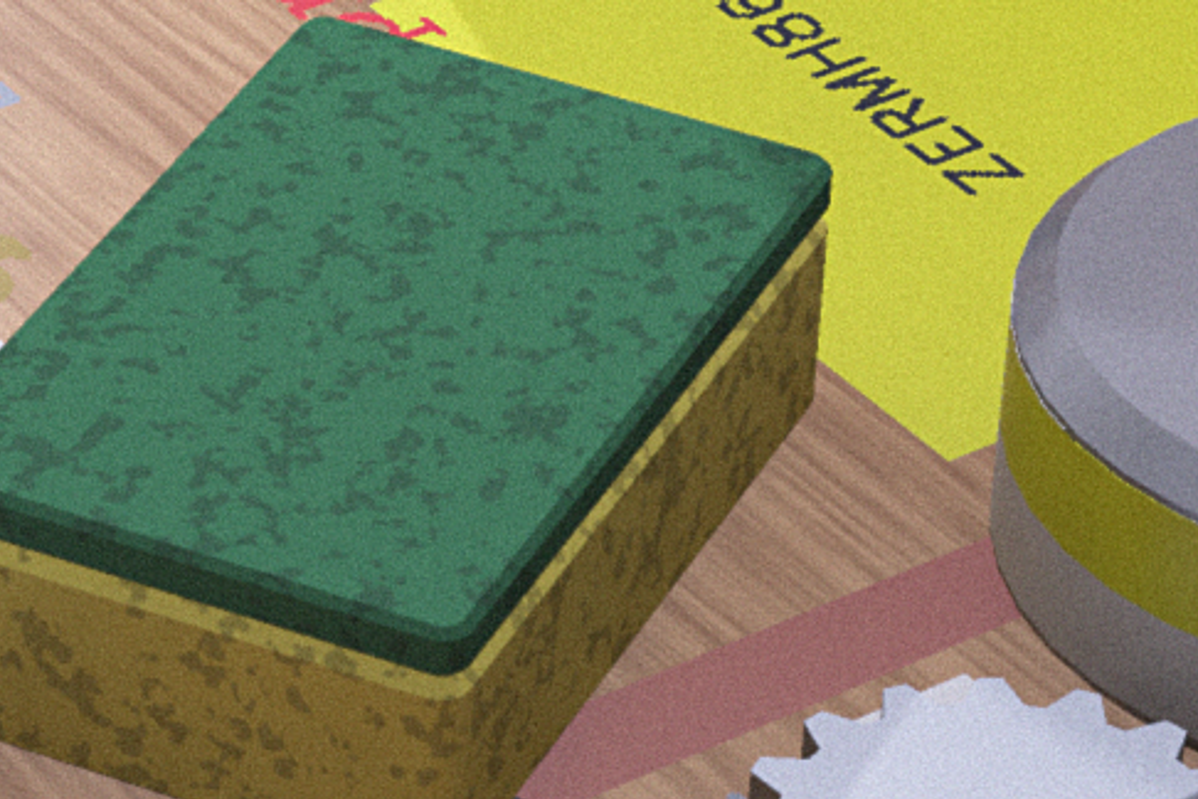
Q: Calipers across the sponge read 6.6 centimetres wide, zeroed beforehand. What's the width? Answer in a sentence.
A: The stated value is 6.6 centimetres.
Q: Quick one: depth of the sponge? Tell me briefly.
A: 65.7 centimetres from the camera.
